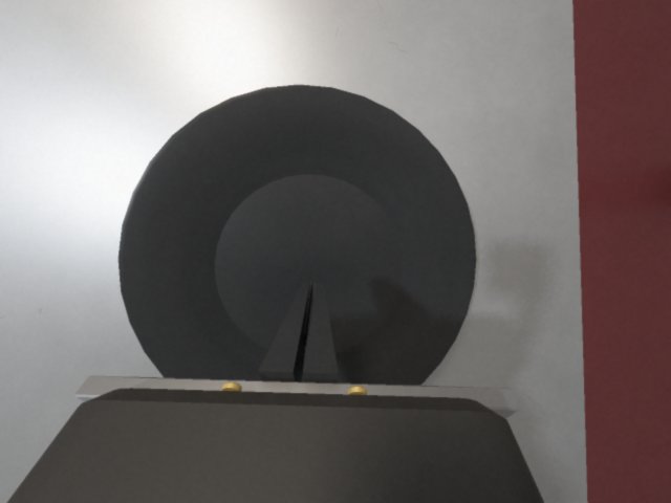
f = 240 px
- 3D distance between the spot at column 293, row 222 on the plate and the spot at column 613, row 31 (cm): 200
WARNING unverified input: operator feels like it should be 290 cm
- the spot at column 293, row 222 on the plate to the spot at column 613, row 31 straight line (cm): 200
